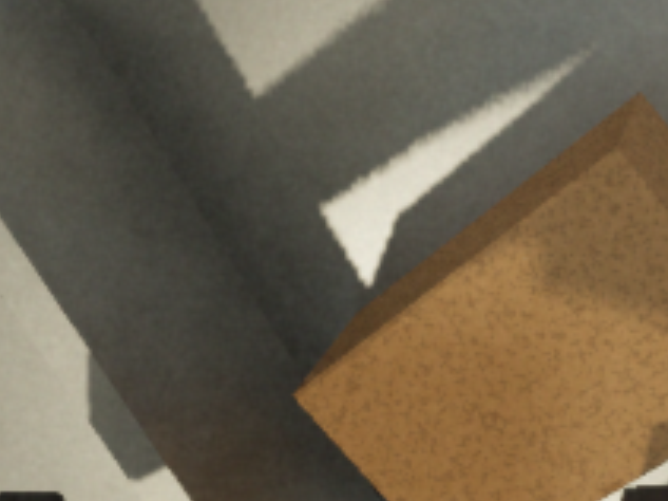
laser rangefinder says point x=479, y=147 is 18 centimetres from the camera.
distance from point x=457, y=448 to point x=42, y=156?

7.5 centimetres.

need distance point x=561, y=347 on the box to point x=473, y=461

2.3 centimetres.

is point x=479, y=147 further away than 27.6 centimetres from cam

No.

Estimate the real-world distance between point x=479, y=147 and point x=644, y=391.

5 centimetres.

